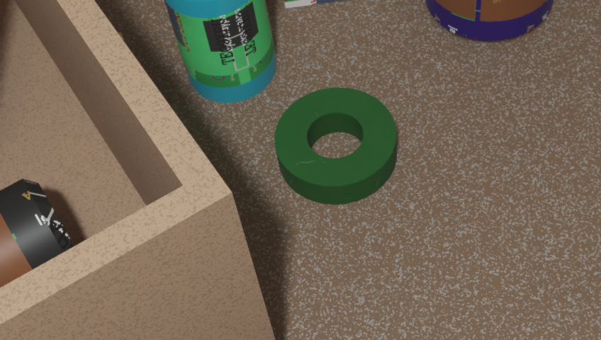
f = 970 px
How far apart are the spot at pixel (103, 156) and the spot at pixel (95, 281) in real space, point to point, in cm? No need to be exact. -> I'd say 24 cm.
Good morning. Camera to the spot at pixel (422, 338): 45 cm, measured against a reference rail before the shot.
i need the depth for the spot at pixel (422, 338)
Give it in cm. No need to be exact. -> You said it's 45 cm.
